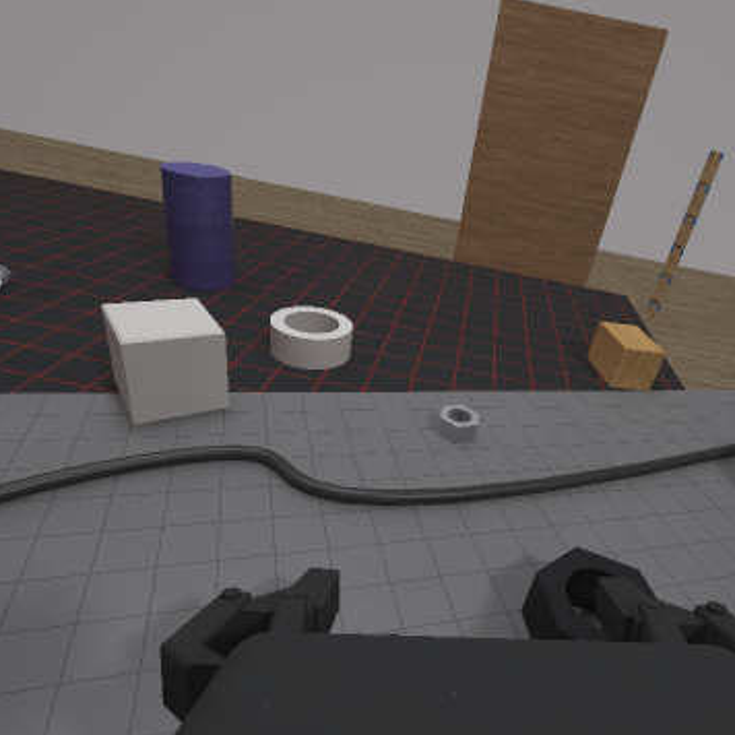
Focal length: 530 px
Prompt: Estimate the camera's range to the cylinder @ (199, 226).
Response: approximately 37.7 centimetres

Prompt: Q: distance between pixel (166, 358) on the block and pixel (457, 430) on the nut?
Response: approximately 13.4 centimetres

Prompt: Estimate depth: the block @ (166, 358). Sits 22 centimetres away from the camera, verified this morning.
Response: 22 centimetres

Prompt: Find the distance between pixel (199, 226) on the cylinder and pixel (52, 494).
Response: approximately 20 centimetres

